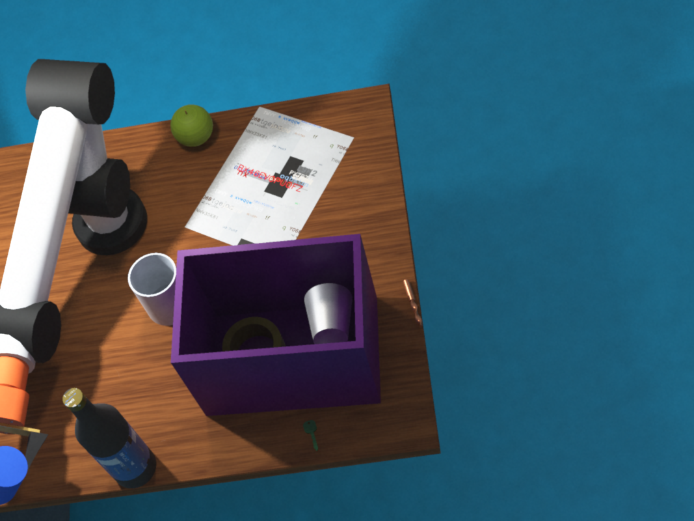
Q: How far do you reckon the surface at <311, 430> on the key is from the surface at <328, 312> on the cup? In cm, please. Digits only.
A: 21
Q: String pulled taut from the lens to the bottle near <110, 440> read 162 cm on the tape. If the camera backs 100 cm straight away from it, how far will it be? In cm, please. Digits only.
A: 262
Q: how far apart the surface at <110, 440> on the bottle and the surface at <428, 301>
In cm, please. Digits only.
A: 109
